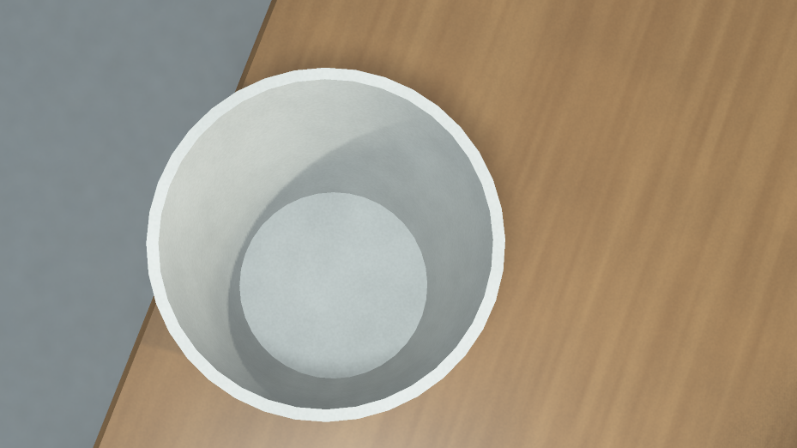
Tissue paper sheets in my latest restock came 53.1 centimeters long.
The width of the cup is 8.9 centimeters.
